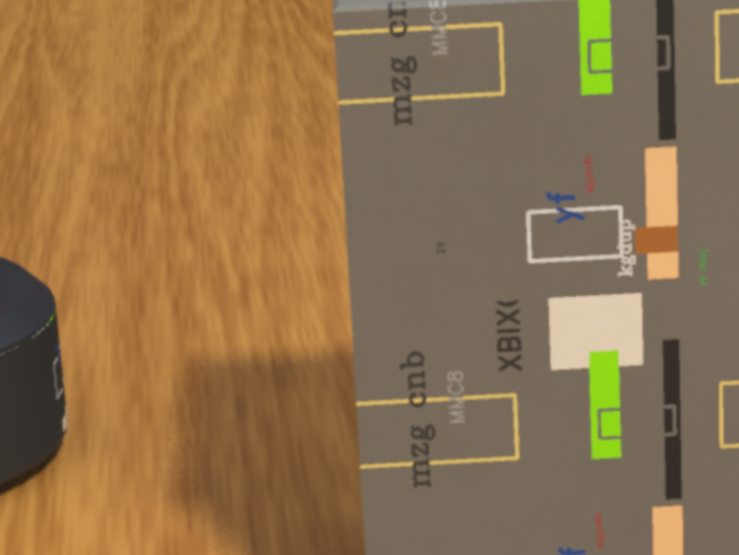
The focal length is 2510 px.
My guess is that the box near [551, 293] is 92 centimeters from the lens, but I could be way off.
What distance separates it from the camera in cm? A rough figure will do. 39 centimeters
